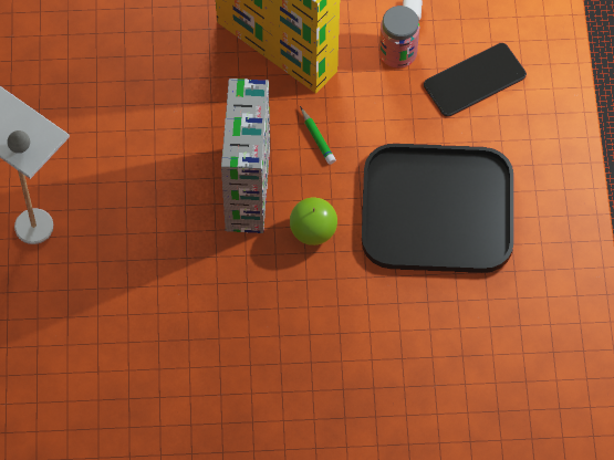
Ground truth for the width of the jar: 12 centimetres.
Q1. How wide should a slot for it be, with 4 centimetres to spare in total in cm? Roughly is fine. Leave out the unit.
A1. 16

